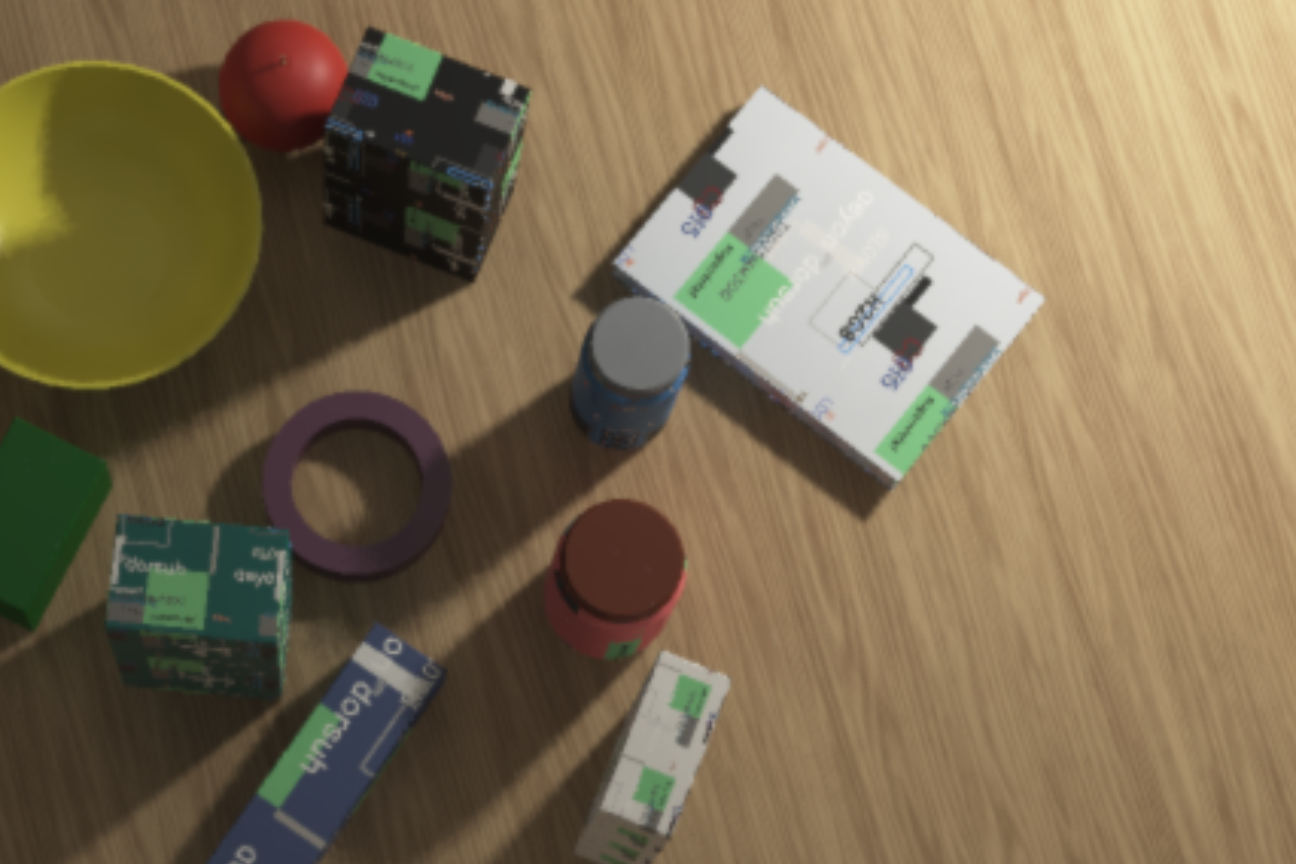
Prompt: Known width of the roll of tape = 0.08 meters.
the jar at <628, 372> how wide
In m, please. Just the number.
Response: 0.04

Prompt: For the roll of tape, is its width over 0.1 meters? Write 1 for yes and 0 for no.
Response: 0

